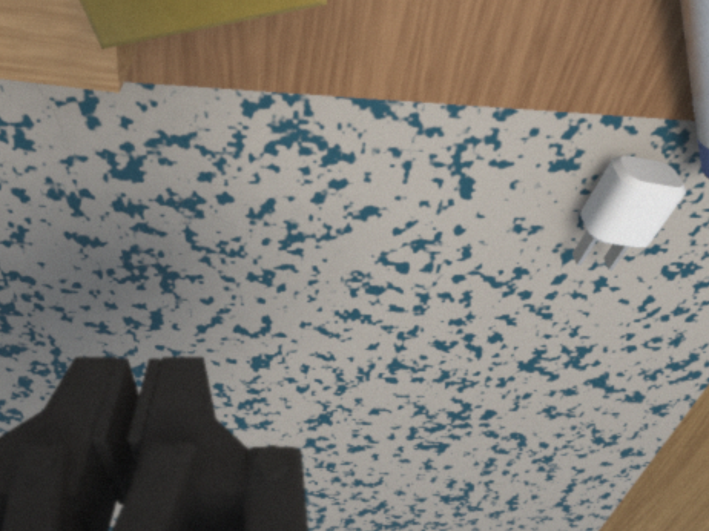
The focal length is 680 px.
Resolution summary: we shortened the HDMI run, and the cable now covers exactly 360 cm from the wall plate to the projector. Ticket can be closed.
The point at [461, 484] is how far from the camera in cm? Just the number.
38.9
